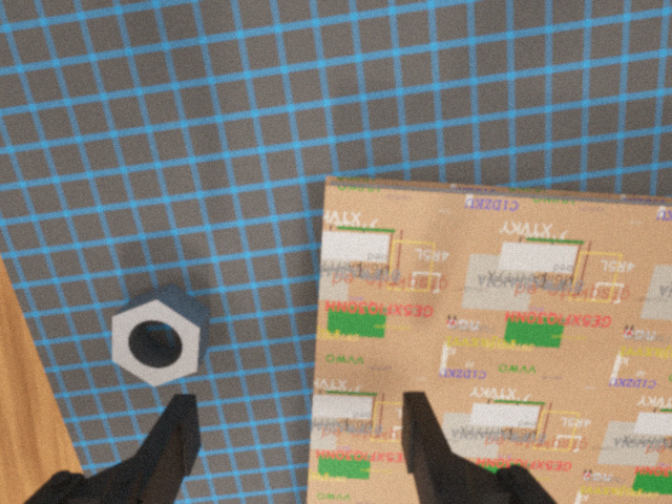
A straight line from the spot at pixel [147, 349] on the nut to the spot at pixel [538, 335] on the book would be 14.9 centimetres long.
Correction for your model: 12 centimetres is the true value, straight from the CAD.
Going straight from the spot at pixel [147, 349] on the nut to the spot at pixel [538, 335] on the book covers 12 centimetres.
